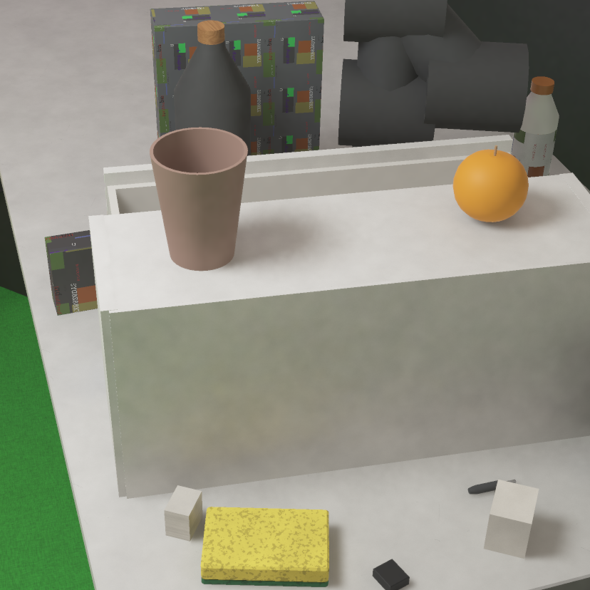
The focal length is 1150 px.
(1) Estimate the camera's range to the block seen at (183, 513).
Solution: 105.2 cm
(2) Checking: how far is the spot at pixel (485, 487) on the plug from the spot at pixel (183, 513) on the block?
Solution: 29.9 cm
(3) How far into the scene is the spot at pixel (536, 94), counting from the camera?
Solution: 152.8 cm
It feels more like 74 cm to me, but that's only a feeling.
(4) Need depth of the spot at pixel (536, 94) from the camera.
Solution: 152.8 cm
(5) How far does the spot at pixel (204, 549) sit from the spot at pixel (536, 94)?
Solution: 81.1 cm
